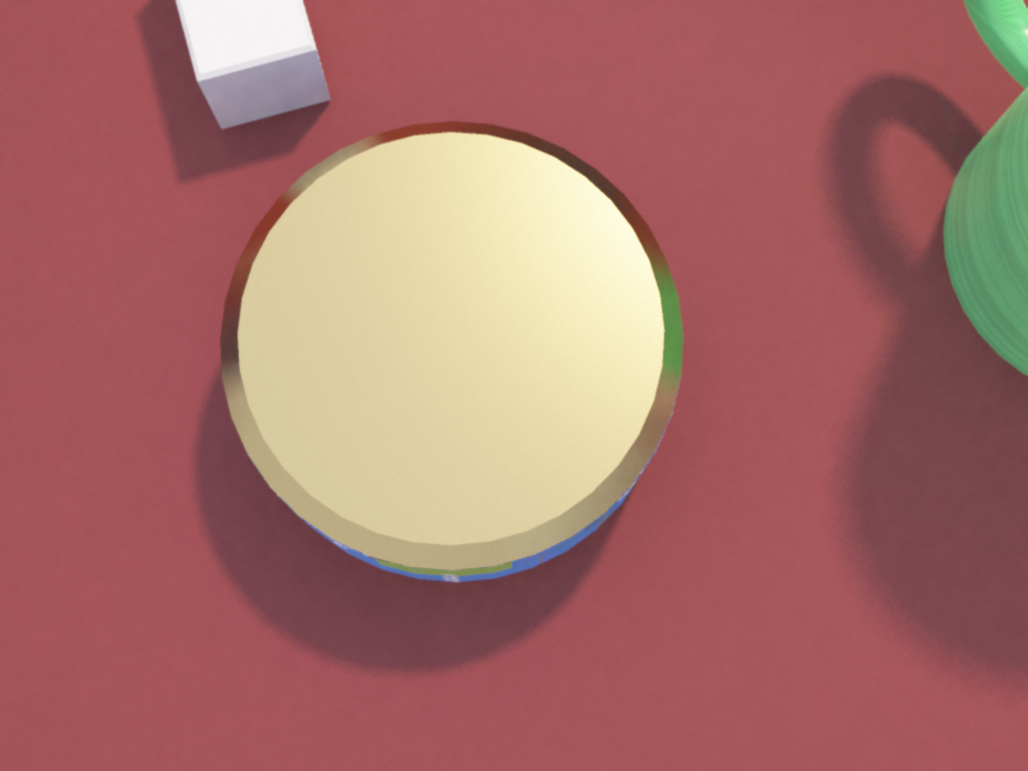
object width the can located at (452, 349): 84mm
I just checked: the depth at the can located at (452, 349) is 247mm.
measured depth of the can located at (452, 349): 247mm
